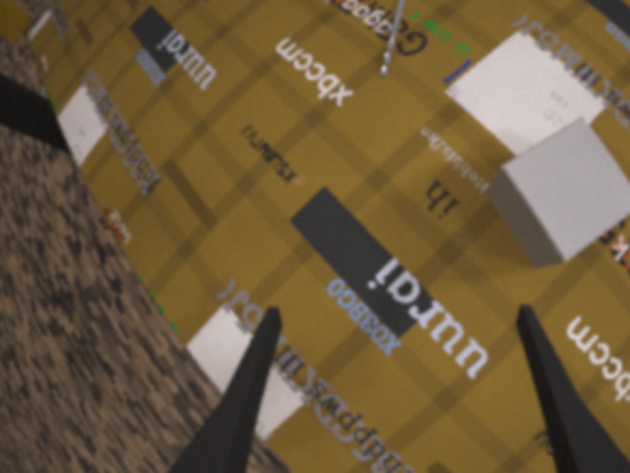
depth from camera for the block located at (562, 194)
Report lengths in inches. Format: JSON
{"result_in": 6}
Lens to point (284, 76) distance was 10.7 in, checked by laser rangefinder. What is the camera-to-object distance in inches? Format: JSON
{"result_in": 10.7}
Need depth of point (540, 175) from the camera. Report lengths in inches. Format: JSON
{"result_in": 6.4}
